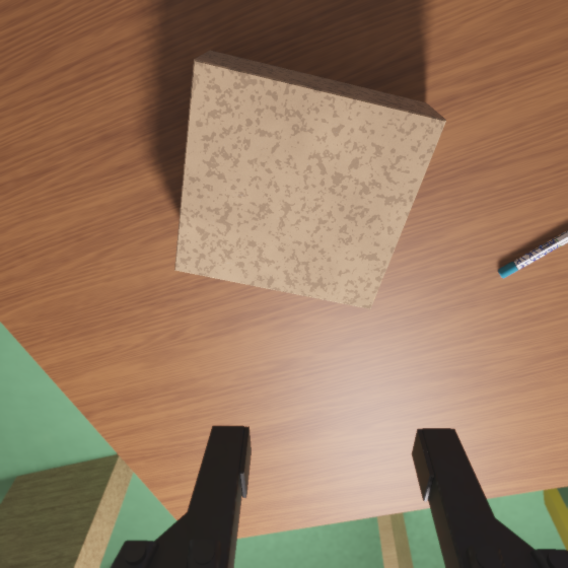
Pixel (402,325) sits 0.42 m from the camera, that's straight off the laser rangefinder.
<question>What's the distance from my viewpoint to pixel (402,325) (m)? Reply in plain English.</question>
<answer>The camera is separated from pixel (402,325) by 0.42 m.</answer>
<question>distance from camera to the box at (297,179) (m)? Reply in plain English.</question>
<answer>The distance from the camera to the box at (297,179) is 0.291 m.</answer>
